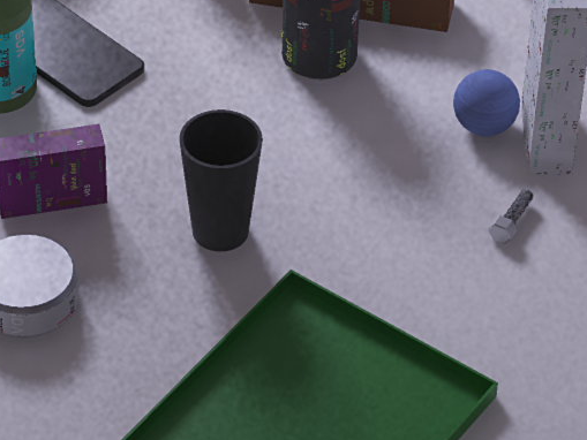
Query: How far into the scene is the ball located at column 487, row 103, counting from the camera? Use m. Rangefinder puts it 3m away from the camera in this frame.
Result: 3m
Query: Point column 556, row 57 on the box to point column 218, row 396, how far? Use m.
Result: approximately 0.51m
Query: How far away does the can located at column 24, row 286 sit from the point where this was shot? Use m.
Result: approximately 2.82m
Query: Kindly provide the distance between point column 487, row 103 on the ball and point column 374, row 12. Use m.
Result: approximately 0.24m
